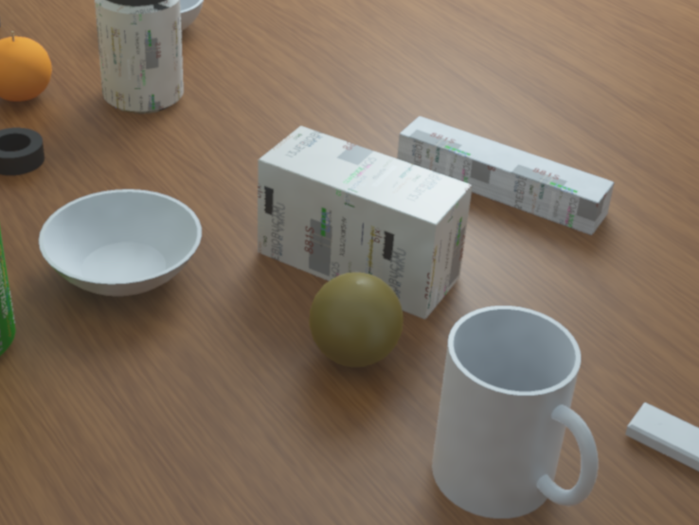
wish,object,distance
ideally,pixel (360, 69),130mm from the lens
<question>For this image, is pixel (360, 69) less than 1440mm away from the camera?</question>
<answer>Yes.</answer>
